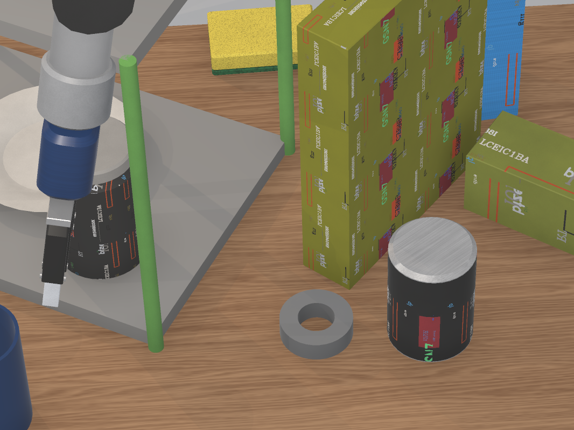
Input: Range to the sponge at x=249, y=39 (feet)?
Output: I'd say 7.3 feet.
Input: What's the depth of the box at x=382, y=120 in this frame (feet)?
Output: About 6.4 feet.
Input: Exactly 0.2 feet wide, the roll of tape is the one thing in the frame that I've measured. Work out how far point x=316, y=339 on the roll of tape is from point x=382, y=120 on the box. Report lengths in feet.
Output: Straight line: 0.6 feet.
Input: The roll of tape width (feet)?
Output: No need to estimate: it's 0.2 feet.
